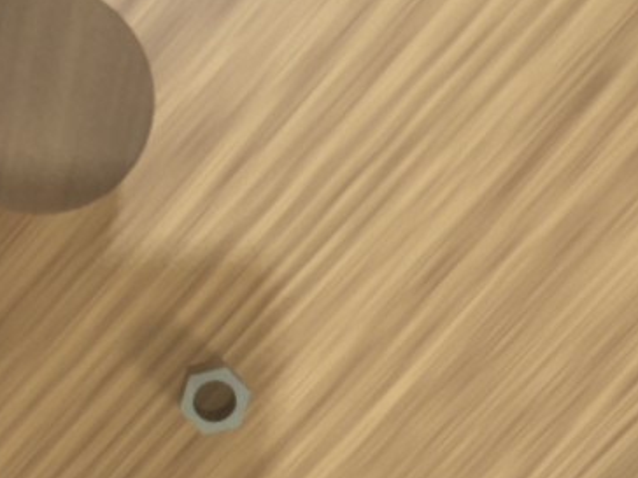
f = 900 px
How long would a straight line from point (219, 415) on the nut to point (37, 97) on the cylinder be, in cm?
10.4
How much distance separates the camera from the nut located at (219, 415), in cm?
18.3
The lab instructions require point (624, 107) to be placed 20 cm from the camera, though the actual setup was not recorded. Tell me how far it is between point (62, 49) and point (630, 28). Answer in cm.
13.5
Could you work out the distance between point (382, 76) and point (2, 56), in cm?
10.2
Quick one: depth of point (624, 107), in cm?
19.6
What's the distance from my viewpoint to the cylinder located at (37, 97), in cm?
9.3
